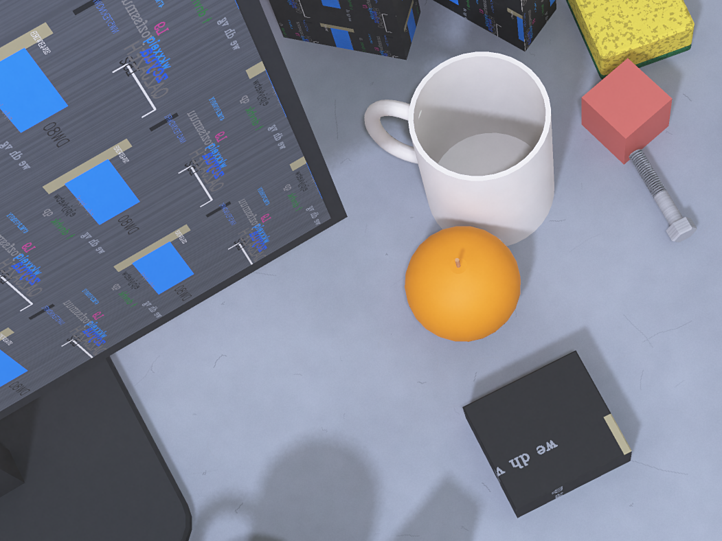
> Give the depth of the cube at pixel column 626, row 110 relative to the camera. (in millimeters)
approx. 910 mm
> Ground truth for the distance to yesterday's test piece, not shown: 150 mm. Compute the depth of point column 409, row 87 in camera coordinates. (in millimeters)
approx. 983 mm
